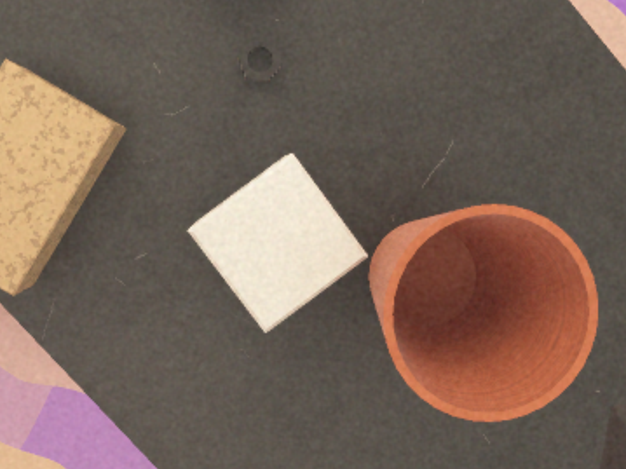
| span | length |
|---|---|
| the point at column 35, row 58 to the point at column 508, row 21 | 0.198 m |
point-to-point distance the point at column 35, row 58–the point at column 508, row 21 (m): 0.198
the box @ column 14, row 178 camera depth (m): 0.294
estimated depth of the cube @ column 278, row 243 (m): 0.288
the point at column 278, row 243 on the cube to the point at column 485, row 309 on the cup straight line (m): 0.095
